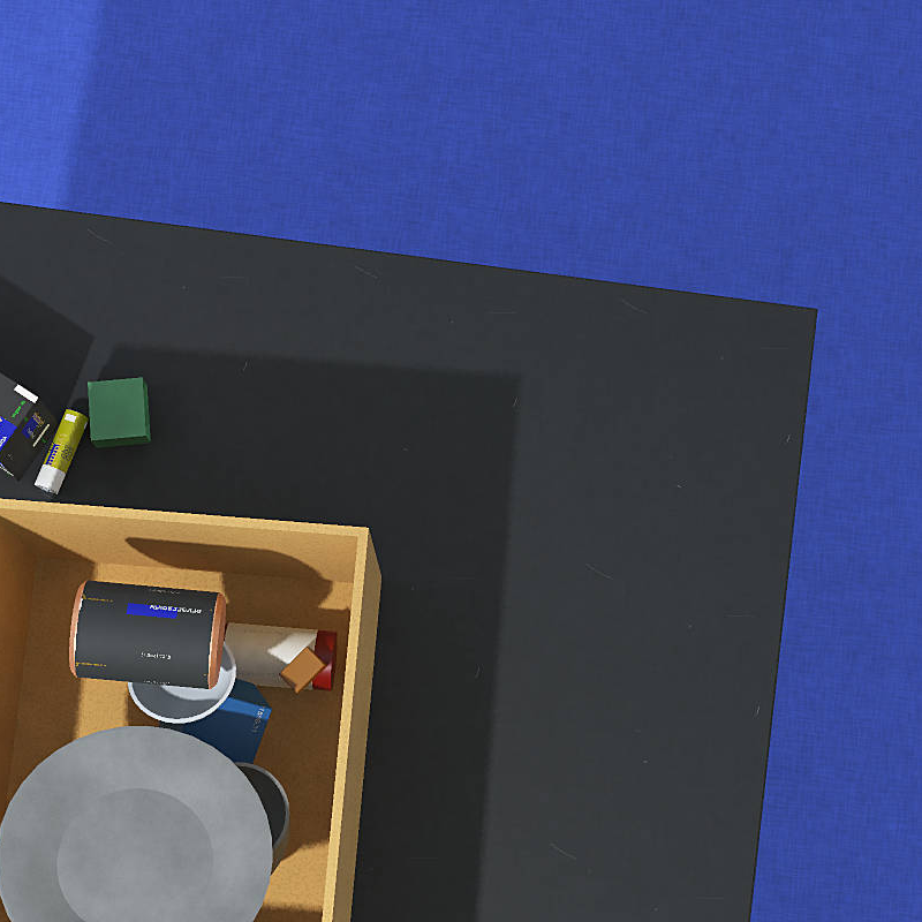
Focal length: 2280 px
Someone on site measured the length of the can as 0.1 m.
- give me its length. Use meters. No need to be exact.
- 0.1 m
